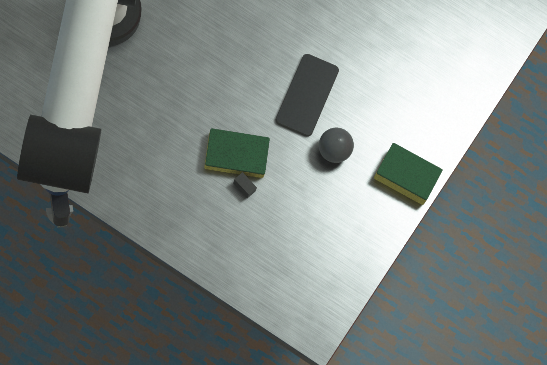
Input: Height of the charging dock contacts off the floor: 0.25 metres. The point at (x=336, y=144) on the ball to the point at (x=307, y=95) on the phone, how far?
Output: 0.14 metres.
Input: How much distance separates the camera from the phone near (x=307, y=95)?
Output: 3.76 metres.
